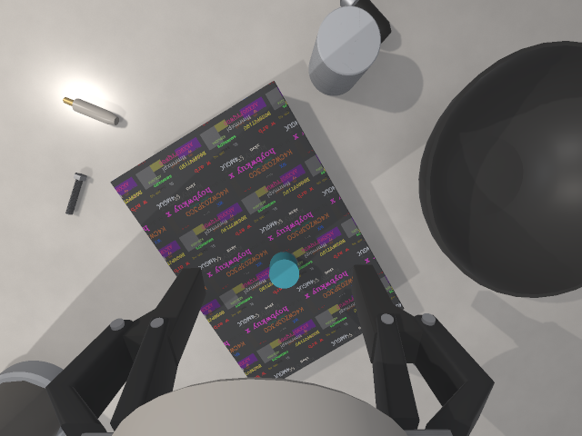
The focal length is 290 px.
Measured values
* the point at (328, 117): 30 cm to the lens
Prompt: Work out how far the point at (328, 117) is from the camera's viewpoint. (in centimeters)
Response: 30 cm

